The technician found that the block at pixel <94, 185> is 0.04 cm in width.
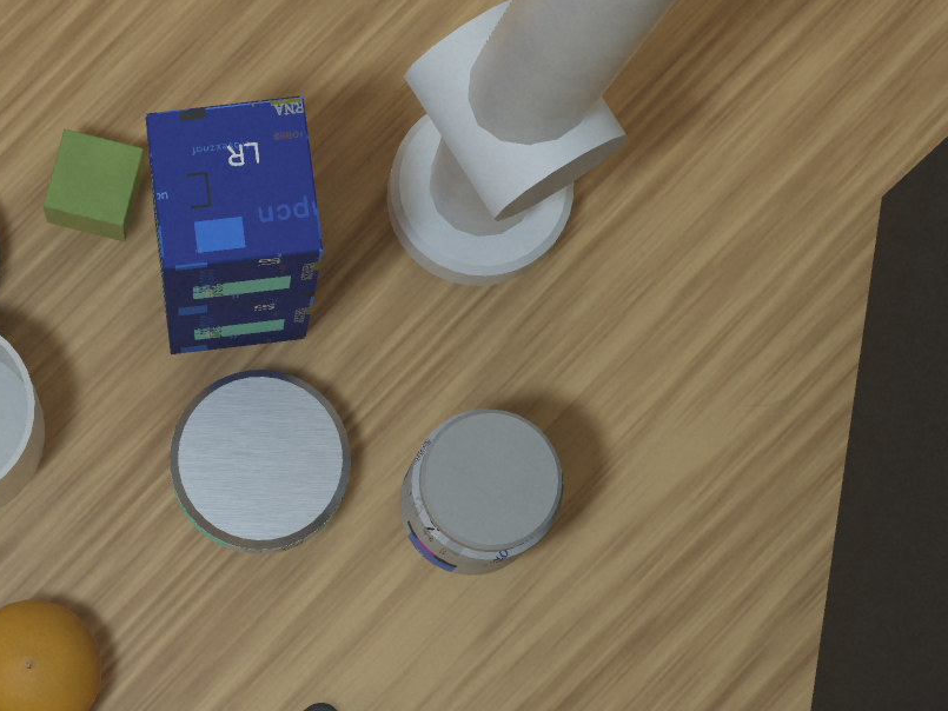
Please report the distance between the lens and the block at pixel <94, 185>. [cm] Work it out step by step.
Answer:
0.04 cm can't be right, so I'll go by the picture.
Real span ~ 4.1 cm
Edges: (52, 174), (136, 195)
Apparent span = sqrt((136 - 52)**2 + (195 - 174)**2) = 87 px
Focal length ~ 2940 px
Depth = focal length * real span / apparent span = 2940 * 4.1 / 87 = 138.6 cm
